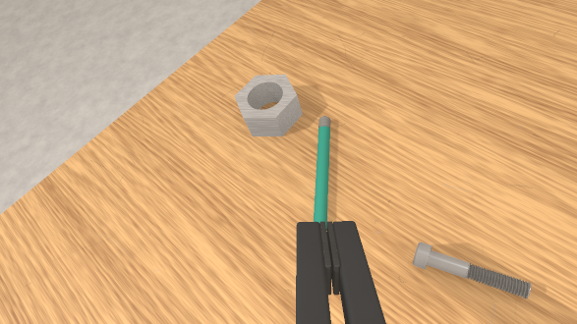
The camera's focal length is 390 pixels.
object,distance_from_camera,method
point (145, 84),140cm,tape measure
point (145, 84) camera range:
140cm.
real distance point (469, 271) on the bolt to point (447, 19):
17.7cm.
